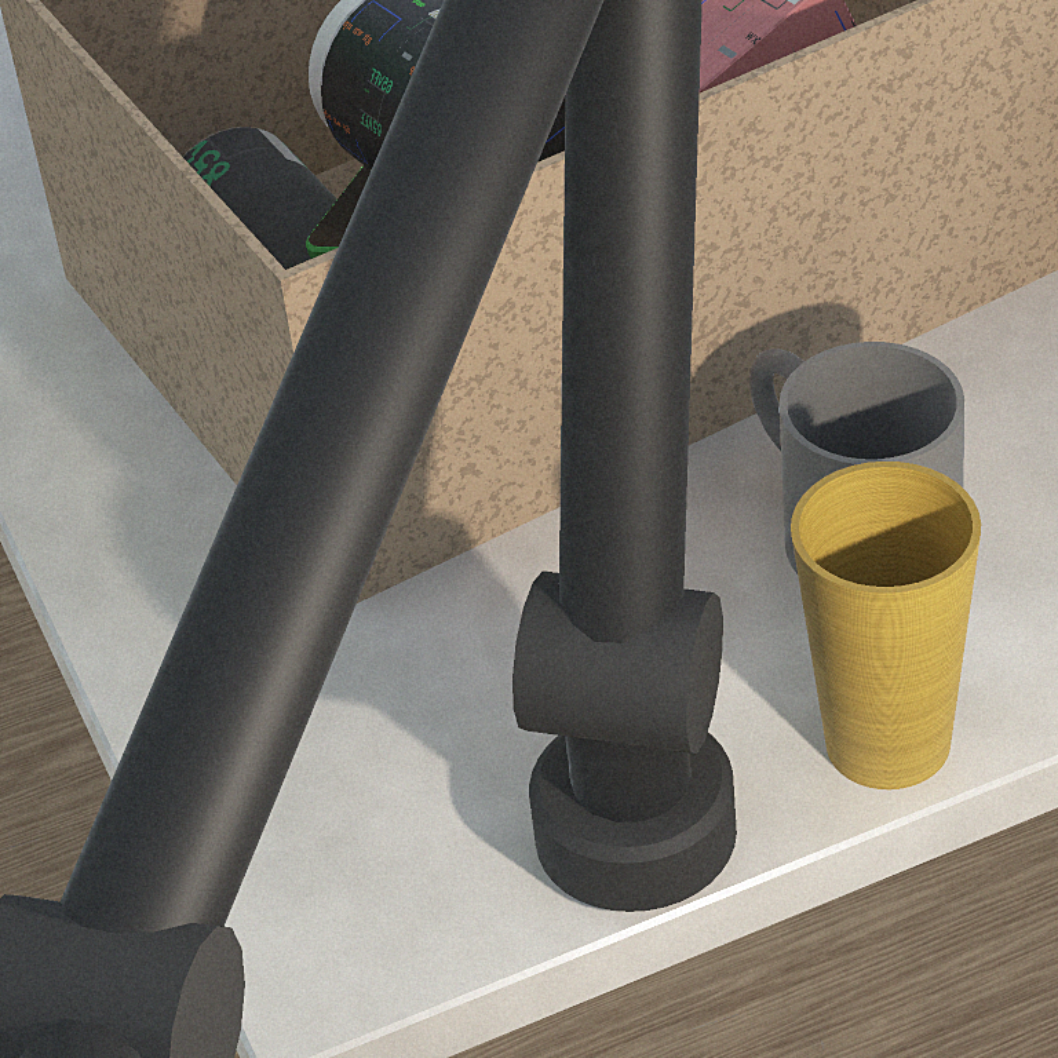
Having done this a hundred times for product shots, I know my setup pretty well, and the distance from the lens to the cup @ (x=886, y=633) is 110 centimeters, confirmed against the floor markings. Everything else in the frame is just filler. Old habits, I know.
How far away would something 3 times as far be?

330 centimeters

